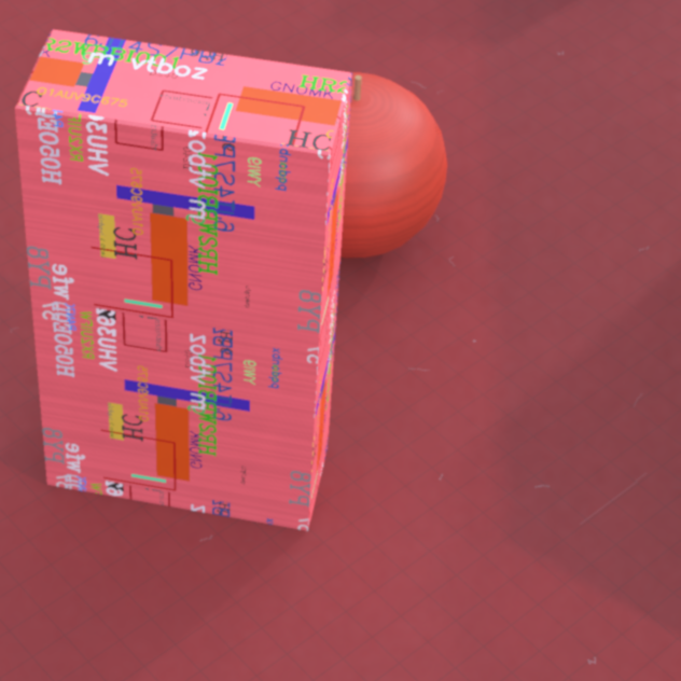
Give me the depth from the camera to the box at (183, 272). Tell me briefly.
The box at (183, 272) sits 22.5 inches from the camera.

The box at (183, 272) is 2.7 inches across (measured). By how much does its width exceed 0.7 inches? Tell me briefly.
It works out to 2 inches.

